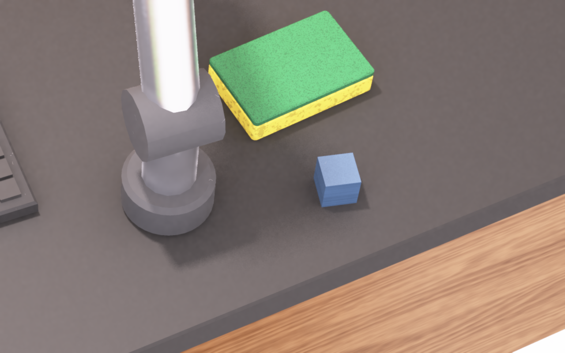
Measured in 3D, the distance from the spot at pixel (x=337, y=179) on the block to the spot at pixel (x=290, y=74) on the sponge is 4.2 in.
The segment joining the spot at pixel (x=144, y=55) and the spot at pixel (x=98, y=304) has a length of 7.7 in.
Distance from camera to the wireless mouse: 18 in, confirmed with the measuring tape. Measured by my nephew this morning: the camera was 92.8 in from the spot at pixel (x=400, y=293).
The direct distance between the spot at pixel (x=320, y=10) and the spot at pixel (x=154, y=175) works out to 10.2 in.
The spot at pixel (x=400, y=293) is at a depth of 92.8 in.
